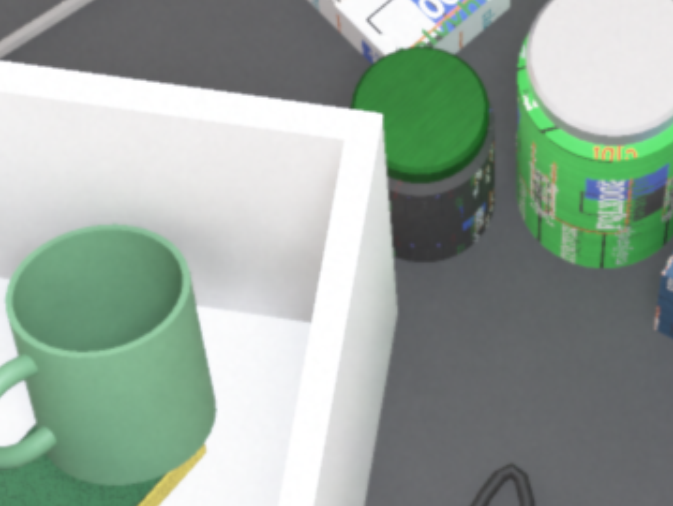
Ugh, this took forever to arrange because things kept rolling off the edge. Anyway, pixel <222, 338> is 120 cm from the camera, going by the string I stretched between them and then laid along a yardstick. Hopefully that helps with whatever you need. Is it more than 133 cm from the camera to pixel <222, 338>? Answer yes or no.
No

